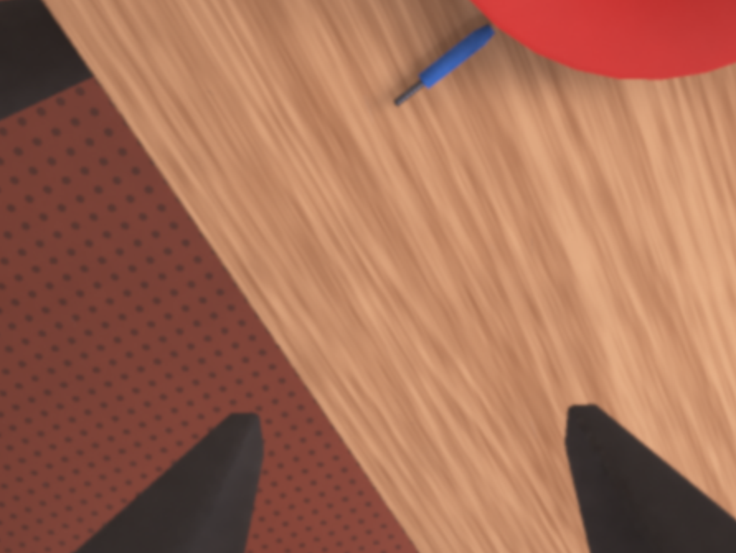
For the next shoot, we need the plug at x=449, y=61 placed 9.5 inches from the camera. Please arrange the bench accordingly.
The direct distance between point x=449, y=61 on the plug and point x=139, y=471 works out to 58.1 inches.
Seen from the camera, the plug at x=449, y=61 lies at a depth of 12.4 inches.
